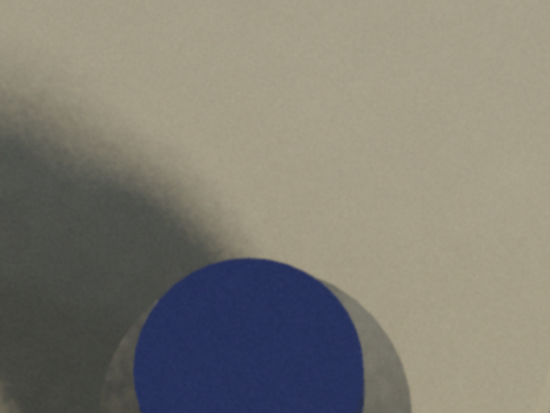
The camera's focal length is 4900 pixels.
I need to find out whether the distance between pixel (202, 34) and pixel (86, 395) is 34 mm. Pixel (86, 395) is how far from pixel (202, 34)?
59 mm.
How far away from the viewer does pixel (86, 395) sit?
730 mm.
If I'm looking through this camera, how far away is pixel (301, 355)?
638 mm.
